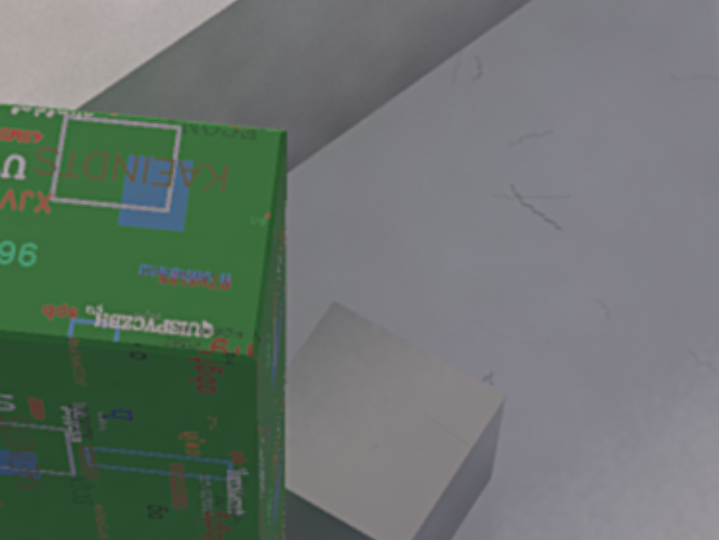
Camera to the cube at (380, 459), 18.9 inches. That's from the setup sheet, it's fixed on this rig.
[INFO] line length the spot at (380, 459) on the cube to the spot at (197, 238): 5.6 inches
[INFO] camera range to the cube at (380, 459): 18.9 inches
